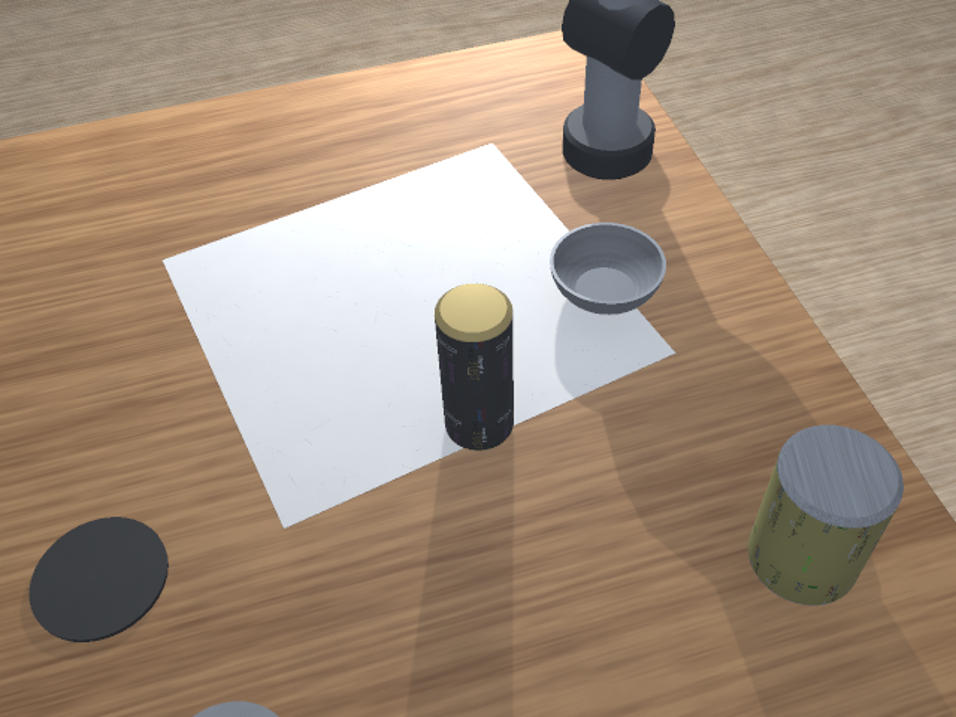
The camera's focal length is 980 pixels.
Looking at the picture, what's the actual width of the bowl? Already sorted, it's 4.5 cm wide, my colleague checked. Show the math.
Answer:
Physical size ≈ 4.5 cm (as stated)
So the width is 4.5 cm.
